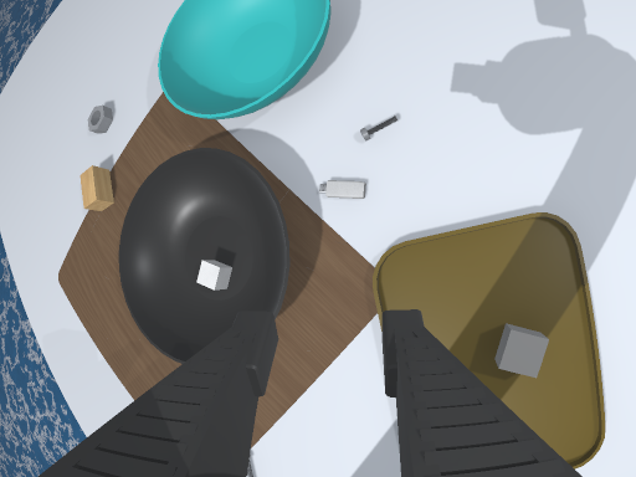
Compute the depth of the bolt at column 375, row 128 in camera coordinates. ~0.327m
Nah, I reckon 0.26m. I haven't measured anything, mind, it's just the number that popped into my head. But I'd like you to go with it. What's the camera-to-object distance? ~0.327m
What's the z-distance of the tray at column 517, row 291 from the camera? ~0.284m
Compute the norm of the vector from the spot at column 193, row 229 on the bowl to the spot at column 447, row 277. ~0.249m
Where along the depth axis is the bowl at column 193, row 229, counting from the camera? ~0.388m
